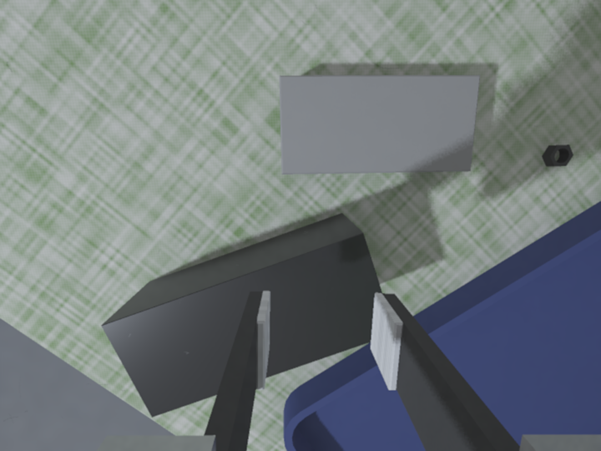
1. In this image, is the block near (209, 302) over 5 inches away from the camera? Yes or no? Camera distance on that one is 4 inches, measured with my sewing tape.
No
